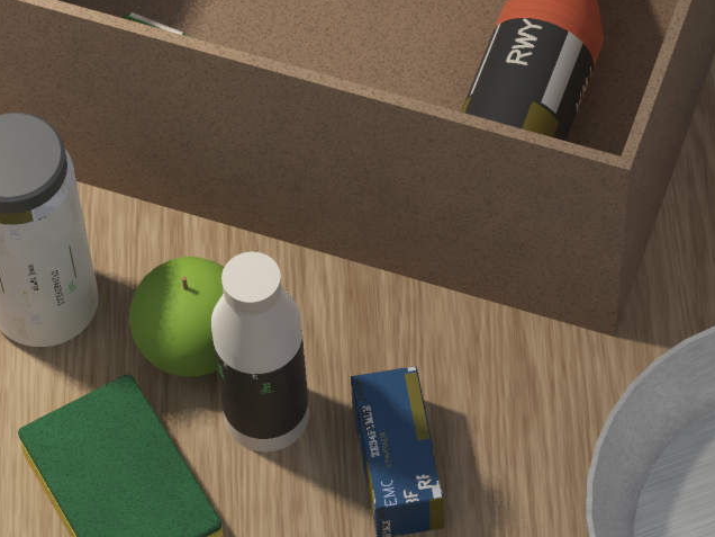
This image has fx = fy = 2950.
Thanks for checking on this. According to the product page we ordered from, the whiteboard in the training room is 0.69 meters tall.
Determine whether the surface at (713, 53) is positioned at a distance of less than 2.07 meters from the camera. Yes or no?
yes
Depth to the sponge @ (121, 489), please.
1.57 meters
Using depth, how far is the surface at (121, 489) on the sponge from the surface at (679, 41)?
0.38 meters
